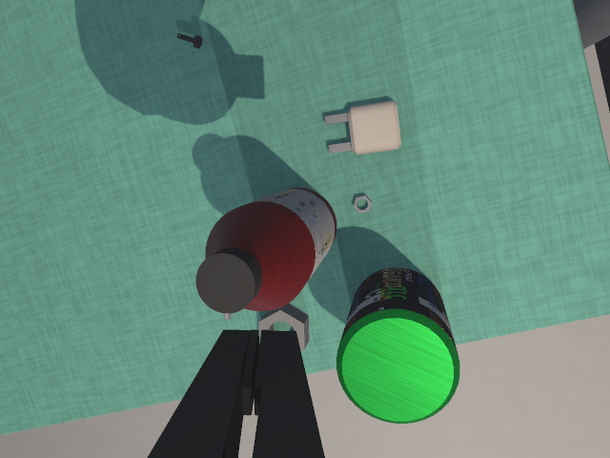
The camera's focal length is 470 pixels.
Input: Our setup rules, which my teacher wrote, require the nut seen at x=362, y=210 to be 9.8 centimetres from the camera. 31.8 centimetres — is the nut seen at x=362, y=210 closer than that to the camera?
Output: no
